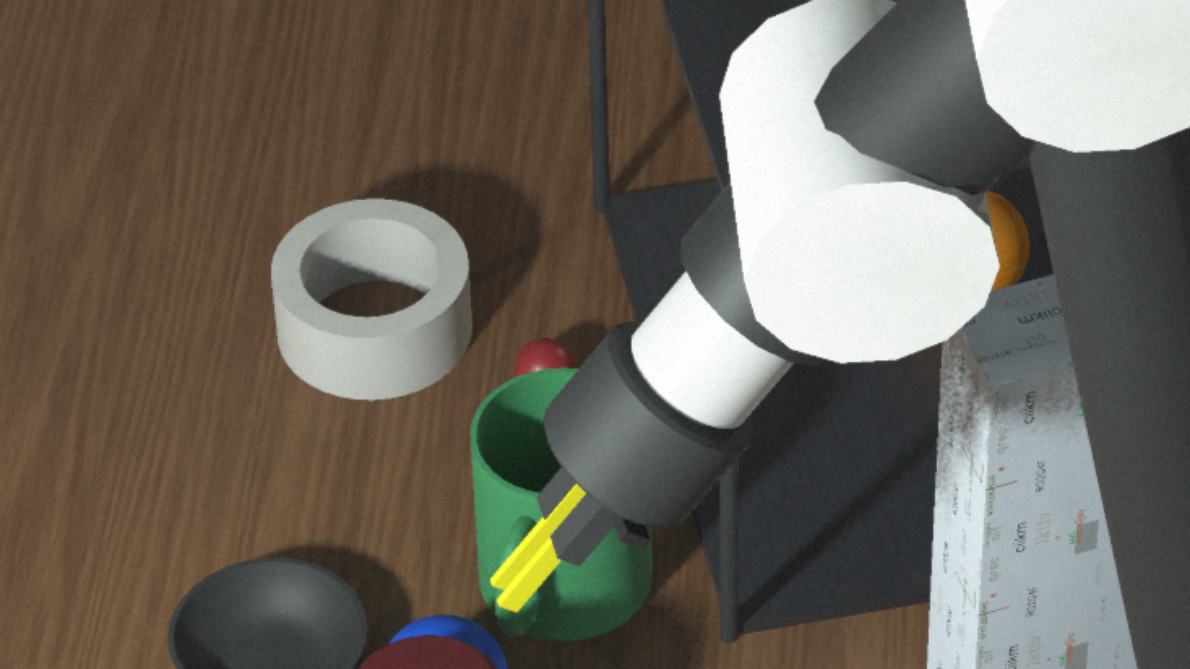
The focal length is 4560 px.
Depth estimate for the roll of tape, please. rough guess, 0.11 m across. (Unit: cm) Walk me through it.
Real size ≈ 10.5 cm
Edge pixels: (275, 305), (469, 292)
Apparent size = √((469 - 275)² + (305 - 292)²) = 194 px
Distance from the camera = focal length · real size / apparent size = 4560 · 10.5 / 194 = 246.8 cm
